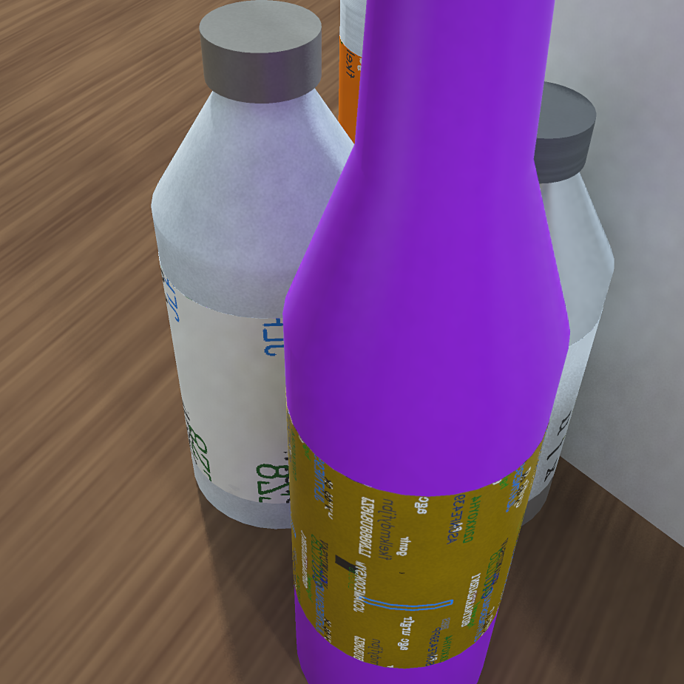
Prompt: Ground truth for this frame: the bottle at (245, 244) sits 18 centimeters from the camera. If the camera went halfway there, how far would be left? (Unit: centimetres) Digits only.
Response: 9

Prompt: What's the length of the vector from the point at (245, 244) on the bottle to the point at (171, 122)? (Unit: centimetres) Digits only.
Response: 24

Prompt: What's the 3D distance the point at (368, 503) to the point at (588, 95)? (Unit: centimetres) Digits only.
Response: 11

